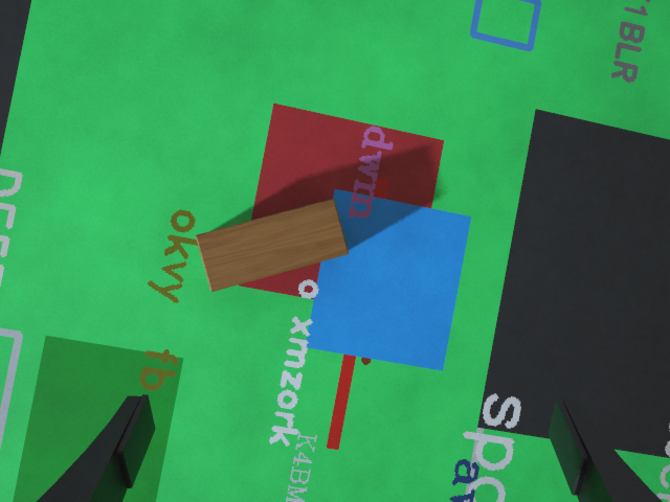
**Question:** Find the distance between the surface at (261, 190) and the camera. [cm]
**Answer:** 26.9 centimeters

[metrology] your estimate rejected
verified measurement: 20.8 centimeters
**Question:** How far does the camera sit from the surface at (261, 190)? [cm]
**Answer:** 20.8 centimeters

